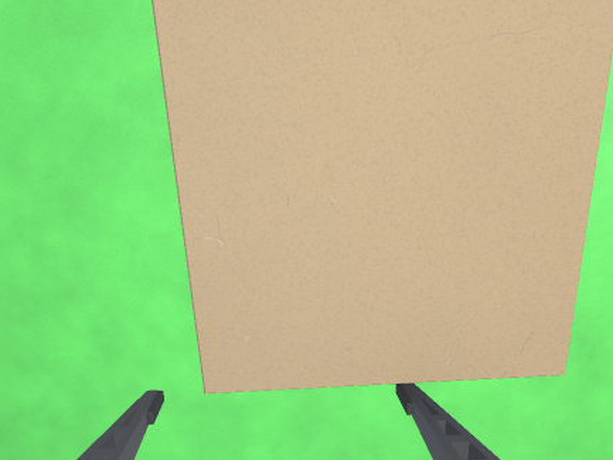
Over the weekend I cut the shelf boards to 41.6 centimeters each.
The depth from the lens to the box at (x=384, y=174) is 12.6 centimeters.
